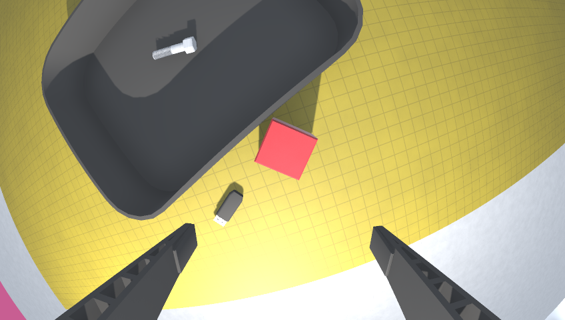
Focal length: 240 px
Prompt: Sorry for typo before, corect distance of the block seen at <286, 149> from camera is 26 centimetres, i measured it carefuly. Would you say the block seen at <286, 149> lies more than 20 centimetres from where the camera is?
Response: Yes

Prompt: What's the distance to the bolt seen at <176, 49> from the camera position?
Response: The depth is 26.9 centimetres.

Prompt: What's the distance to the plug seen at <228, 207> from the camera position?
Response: The camera is 32.3 centimetres from the plug seen at <228, 207>.

